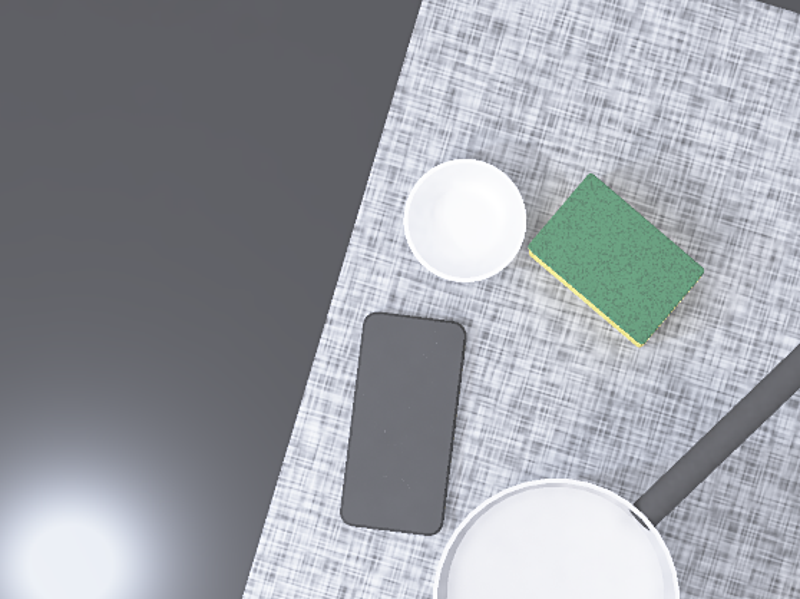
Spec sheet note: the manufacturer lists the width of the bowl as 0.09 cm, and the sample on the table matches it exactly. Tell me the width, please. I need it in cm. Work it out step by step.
0.09 cm can't be right, so I'll go by the picture.
Depth ≈ 151.9 cm
Endpoints: (405, 220), (525, 220)
Span in the image = 525 - 405 = 120 px
Focal length ≈ 2110 px
Physical span = depth × span in the image / focal length = 151.9 × 120 / 2110 = 8.6 cm
